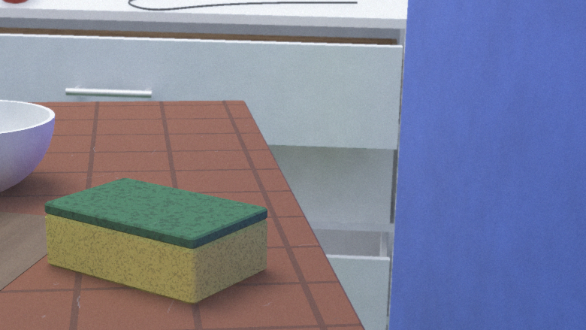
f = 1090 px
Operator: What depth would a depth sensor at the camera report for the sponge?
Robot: Approx. 21.7 inches.
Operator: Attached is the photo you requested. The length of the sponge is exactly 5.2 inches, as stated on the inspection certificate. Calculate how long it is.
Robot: 5.2 inches.
